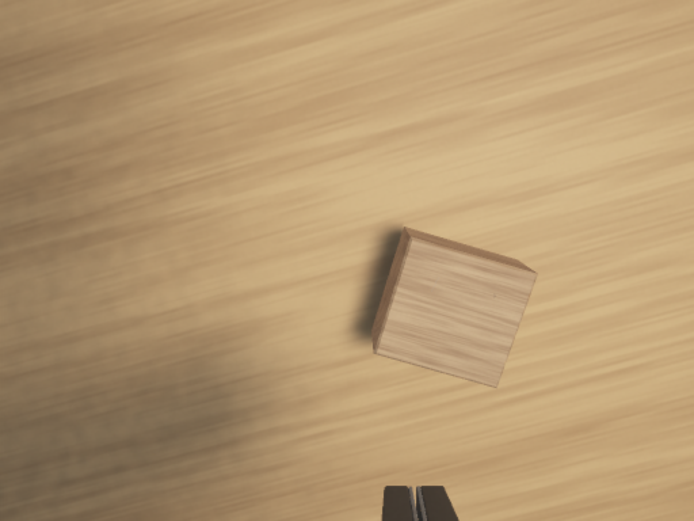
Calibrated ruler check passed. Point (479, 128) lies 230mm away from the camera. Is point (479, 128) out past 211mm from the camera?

yes

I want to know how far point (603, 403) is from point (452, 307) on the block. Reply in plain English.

Measured point to point, point (452, 307) on the block and point (603, 403) are 90mm apart.

